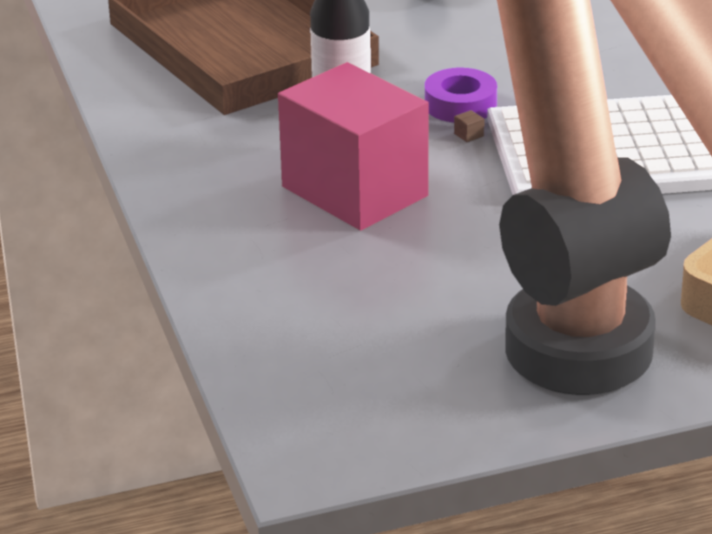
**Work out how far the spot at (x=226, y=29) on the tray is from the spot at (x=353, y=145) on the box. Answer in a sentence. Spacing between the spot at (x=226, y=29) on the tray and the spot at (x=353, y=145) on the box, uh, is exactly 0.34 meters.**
In the real scene, the spot at (x=226, y=29) on the tray and the spot at (x=353, y=145) on the box are separated by 0.34 meters, point to point.

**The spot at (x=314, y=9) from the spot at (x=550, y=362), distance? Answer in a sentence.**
As the crow flies, the spot at (x=314, y=9) to the spot at (x=550, y=362) is 0.41 meters.

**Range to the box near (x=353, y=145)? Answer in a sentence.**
The camera is separated from the box near (x=353, y=145) by 1.5 meters.

